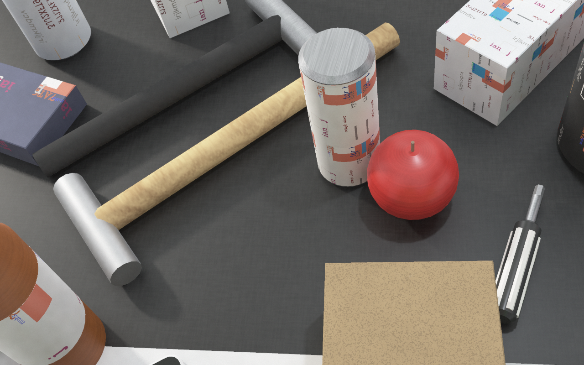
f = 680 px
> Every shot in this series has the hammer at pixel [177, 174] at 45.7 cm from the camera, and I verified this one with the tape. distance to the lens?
Depth: 45.7 cm.
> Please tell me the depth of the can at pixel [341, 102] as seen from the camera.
Depth: 37.9 cm.
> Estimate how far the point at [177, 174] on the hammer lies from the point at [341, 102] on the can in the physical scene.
13.7 cm
